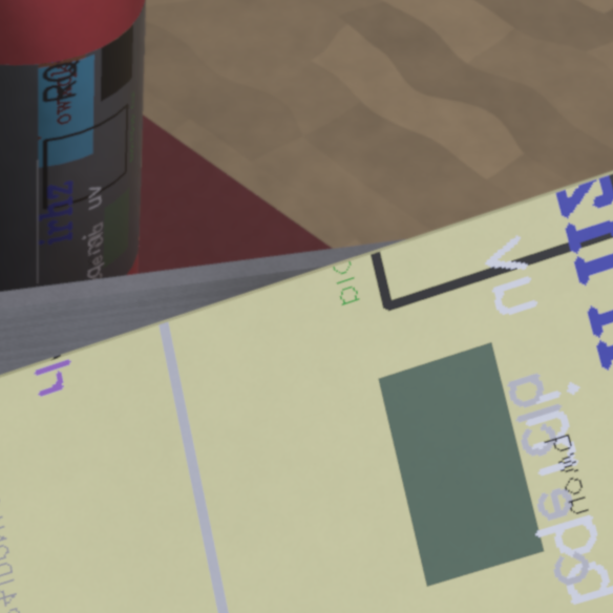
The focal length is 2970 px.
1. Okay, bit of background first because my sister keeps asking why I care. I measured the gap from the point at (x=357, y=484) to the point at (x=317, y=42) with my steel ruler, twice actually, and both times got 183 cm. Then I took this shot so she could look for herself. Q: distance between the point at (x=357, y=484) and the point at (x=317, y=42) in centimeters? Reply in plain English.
The point at (x=357, y=484) and the point at (x=317, y=42) are 183 cm apart.
